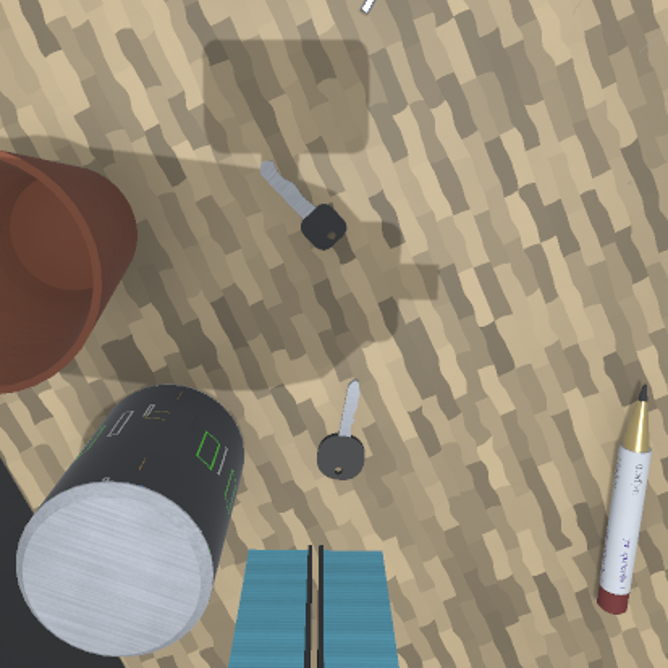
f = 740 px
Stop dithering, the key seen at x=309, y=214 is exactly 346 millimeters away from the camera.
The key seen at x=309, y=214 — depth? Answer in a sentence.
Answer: Seen from the camera, the key seen at x=309, y=214 lies at a depth of 346 millimeters.
